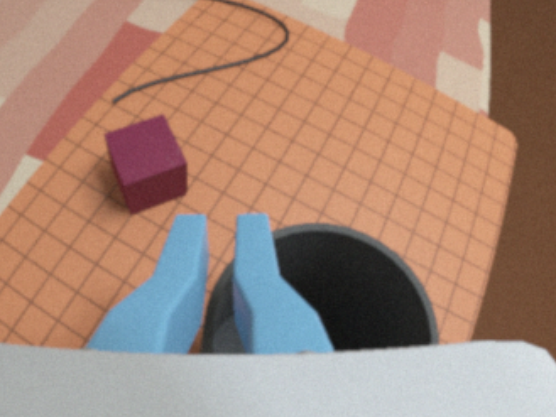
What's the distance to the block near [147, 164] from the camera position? roughly 22.8 cm
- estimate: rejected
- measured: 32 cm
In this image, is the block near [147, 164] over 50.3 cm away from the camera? no
